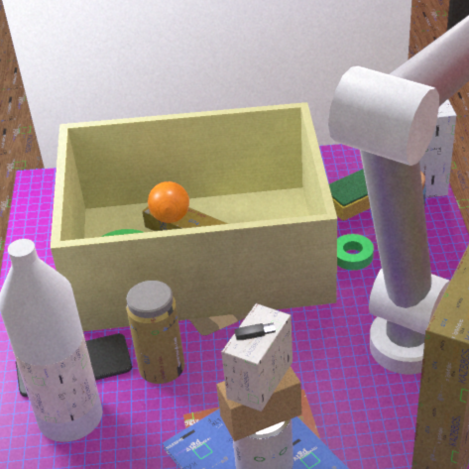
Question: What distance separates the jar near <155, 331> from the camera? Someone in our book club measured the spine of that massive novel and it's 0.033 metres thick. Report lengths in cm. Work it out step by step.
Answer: Real span ≈ 6.4 cm
Opposite edges: (132, 336), (178, 327)
Span in pixels = √((178 − 132)² + (336 − 327)²) = 47 px
Focal length ≈ 960 px
Distance from the camera = focal length × real span / span in pixels = 960 × 6.4 / 47 = 130.7 cm
